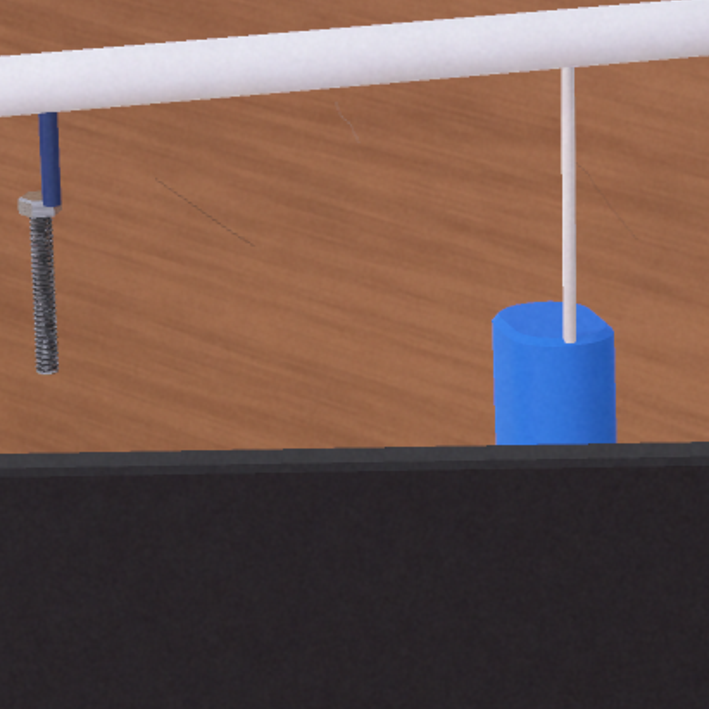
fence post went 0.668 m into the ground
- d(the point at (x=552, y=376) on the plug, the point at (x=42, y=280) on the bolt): 0.113 m
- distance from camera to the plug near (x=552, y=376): 0.96 m
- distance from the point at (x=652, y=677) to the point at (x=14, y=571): 0.093 m
